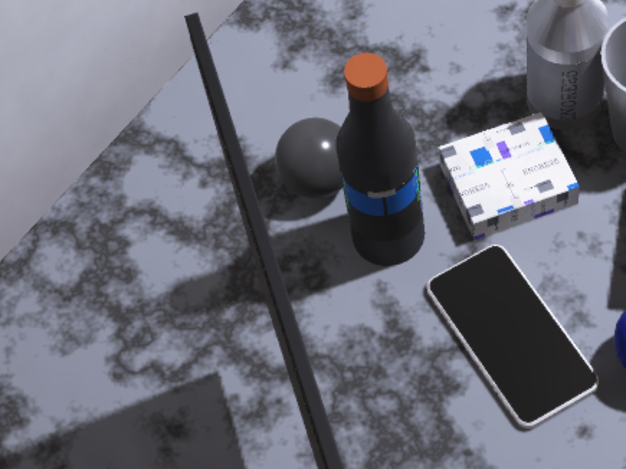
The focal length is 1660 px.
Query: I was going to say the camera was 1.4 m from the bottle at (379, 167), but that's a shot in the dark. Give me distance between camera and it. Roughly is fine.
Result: Roughly 1.2 m.
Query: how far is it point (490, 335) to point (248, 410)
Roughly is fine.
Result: ~0.2 m
